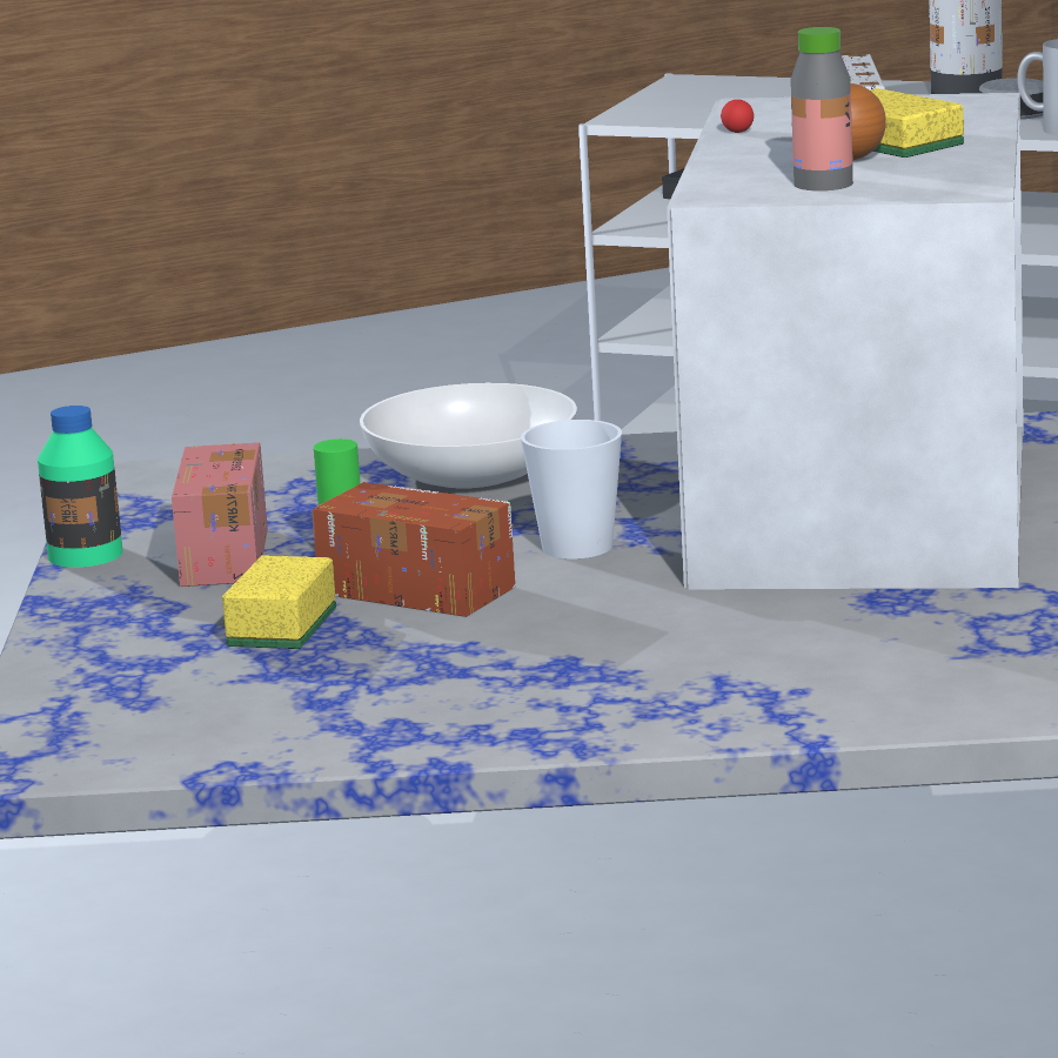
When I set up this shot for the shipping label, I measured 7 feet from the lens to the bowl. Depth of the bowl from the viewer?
7 feet
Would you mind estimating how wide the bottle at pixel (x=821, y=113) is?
about 0.1 feet
